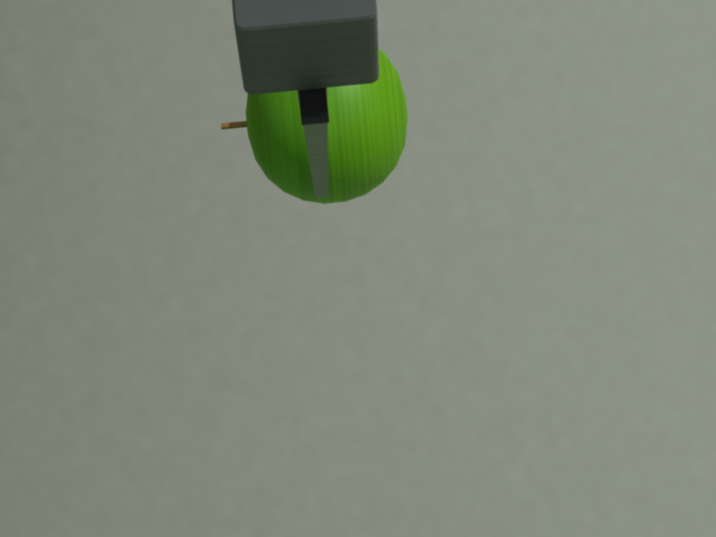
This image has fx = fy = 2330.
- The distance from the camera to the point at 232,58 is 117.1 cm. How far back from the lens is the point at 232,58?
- Using the given value, 117.1 cm.
